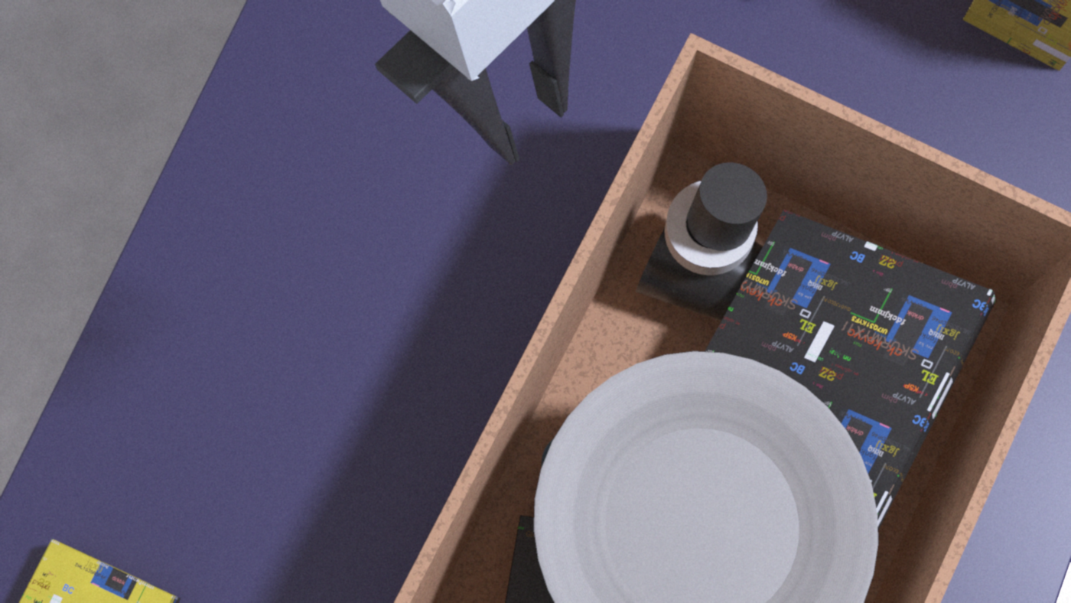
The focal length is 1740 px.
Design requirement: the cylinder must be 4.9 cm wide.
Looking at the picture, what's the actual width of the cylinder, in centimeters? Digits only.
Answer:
3.9
